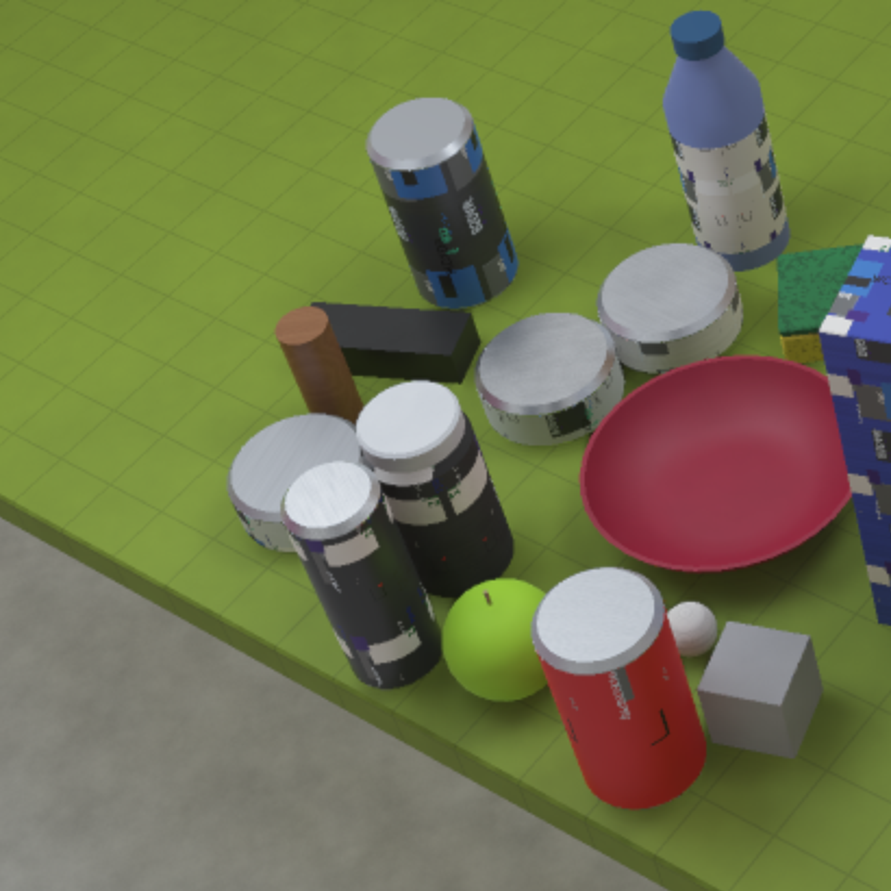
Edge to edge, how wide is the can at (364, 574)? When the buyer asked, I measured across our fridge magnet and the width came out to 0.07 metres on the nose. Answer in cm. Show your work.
Depth: about 126.1 cm
Opposite edges: (317, 597), (408, 554)
Size in the image = sqrt((408 - 317)^2 + (597 - 554)^2) = 101 px
Focal length: about 2420 px
True size = depth * size in the image / focal length = 126.1 * 101 / 2420 = 5.3 cm
